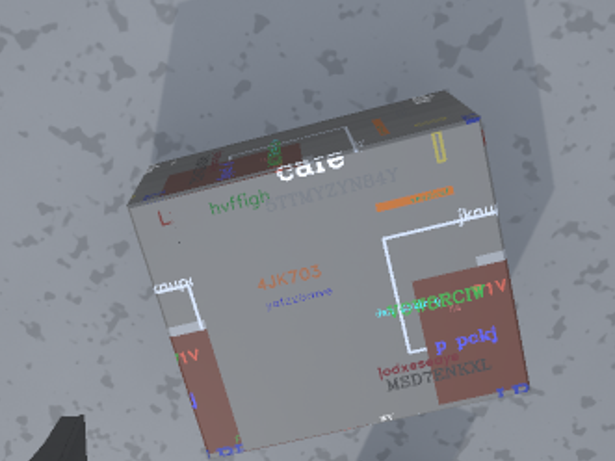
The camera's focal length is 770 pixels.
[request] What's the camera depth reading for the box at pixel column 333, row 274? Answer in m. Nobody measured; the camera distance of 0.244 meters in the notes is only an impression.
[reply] about 0.19 meters
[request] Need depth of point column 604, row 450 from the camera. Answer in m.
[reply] about 0.258 meters
